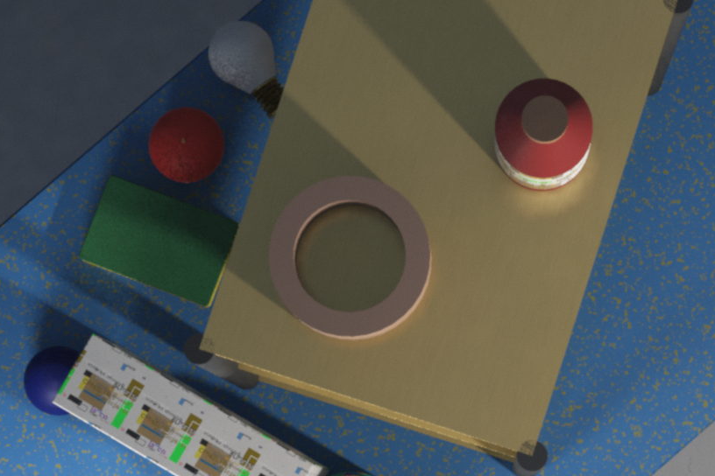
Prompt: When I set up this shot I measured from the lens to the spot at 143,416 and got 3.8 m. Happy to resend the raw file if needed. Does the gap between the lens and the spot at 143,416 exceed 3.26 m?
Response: yes

